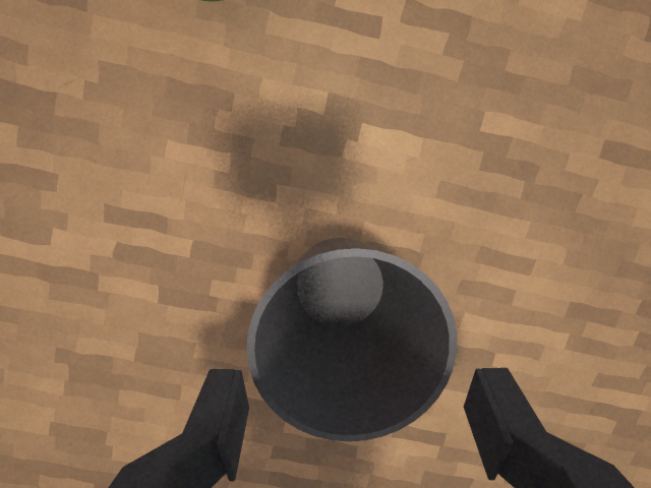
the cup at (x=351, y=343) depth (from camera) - 20.2cm
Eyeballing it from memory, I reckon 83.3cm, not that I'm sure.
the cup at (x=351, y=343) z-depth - 20.2cm
